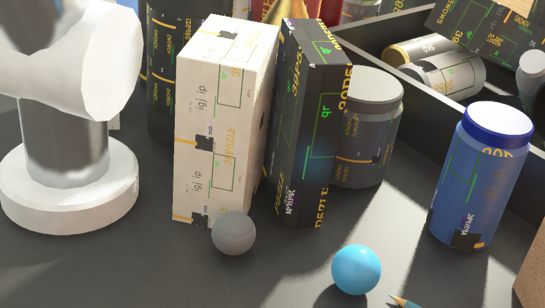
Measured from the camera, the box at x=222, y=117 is 519 mm away.
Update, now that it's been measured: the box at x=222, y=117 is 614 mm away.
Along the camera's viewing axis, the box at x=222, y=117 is 614 mm out.
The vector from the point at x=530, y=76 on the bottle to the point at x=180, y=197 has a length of 504 mm.
